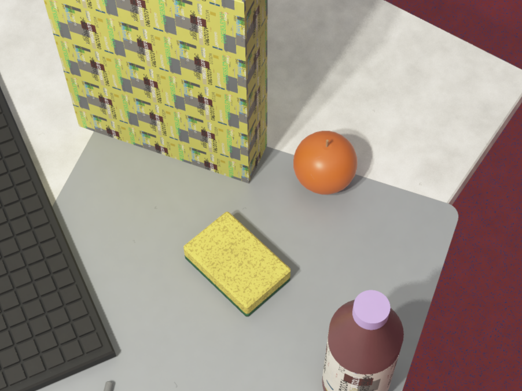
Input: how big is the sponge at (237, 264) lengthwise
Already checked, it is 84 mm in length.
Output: It's 84 mm.
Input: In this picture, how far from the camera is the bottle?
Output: That's 730 mm.
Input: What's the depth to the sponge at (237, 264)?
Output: That's 866 mm.
